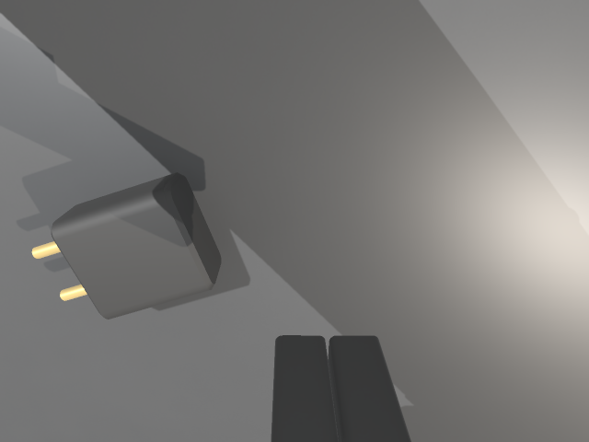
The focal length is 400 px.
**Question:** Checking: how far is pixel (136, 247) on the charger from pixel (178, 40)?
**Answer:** Around 6.8 cm.

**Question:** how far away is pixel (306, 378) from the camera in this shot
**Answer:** 8.7 cm, roughly.

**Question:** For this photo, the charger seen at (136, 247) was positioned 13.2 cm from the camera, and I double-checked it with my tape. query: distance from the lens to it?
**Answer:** Based on your figure, 13.2 cm.

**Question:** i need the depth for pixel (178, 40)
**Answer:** The camera is 13 cm from pixel (178, 40).

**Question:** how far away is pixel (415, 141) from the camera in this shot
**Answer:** The depth is 14.4 cm.

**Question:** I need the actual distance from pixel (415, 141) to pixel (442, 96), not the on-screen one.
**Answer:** 1.7 cm

